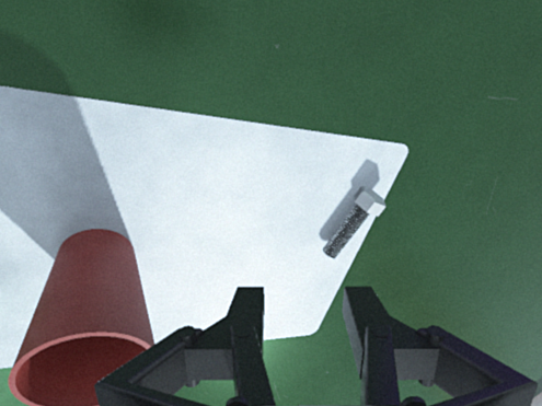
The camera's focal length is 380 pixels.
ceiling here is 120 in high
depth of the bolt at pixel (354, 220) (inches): 13
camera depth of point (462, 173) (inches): 15
